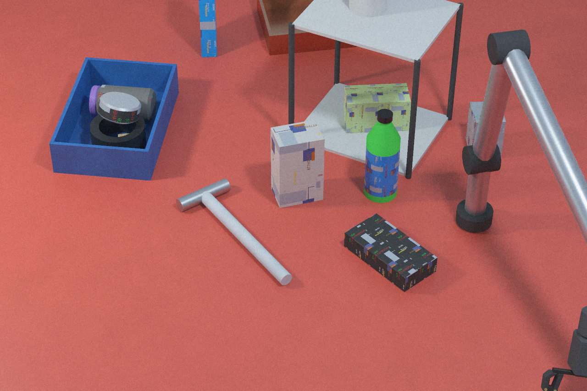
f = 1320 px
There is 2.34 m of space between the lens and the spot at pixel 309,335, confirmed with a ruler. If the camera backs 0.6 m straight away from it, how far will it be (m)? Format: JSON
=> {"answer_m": 2.94}
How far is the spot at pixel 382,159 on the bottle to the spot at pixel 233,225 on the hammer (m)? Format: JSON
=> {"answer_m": 0.31}
